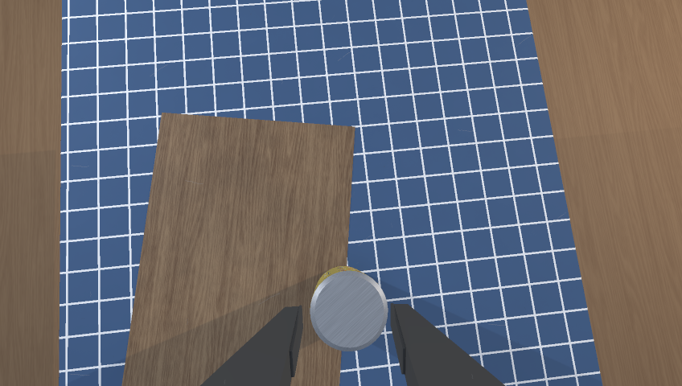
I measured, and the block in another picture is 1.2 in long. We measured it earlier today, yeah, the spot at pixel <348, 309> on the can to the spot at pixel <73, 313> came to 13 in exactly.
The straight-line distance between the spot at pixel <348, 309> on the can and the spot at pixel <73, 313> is 13 in.
